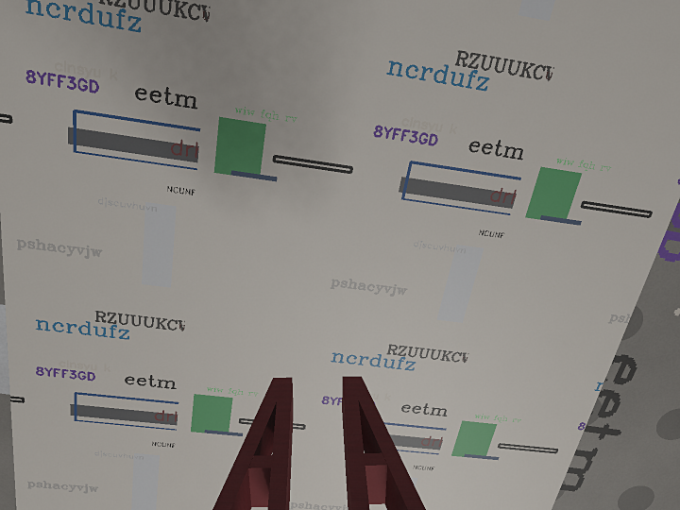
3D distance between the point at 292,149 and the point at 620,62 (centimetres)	10
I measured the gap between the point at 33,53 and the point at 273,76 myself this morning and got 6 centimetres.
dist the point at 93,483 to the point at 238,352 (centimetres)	7
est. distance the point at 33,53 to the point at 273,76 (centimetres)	6
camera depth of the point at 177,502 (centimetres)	22
